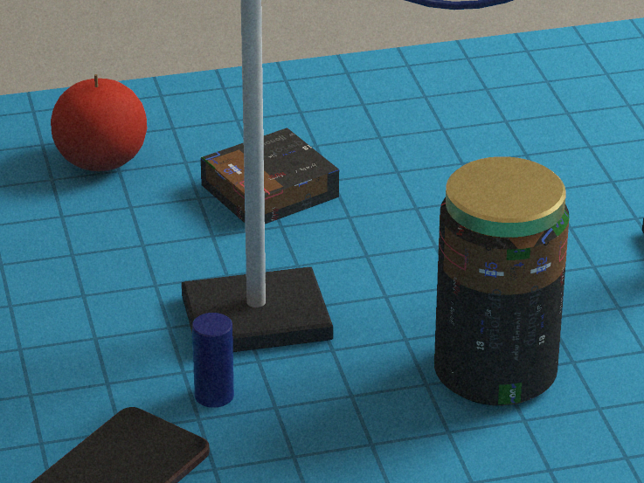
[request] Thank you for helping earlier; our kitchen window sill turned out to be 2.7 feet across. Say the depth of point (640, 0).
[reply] 12.9 feet
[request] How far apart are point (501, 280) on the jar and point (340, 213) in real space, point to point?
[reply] 0.9 feet
